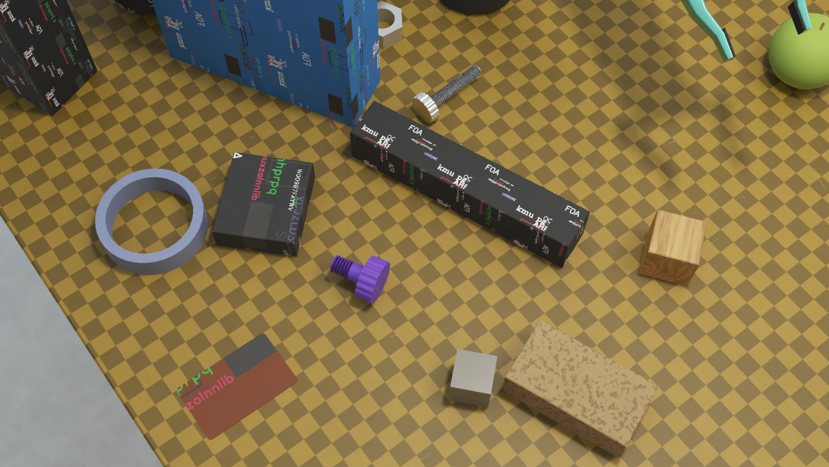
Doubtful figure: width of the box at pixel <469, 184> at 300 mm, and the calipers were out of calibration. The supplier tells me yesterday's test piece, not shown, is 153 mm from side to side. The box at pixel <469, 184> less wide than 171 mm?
Yes.
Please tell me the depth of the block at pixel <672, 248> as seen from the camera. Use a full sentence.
The block at pixel <672, 248> has a depth from the camera of 876 mm.
